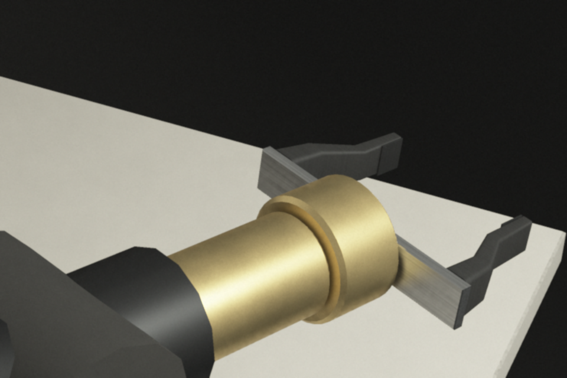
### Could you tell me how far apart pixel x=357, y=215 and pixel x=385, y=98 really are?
around 183.9 cm

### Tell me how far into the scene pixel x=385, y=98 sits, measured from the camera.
around 256.1 cm

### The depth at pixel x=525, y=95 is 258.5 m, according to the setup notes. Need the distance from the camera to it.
About 258.5 cm, going by the photo. Is 258.5 m a typo?

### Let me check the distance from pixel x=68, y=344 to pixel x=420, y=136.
around 189.9 cm

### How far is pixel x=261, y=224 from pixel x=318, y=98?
around 183.9 cm

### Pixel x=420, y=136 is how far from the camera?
around 247.9 cm

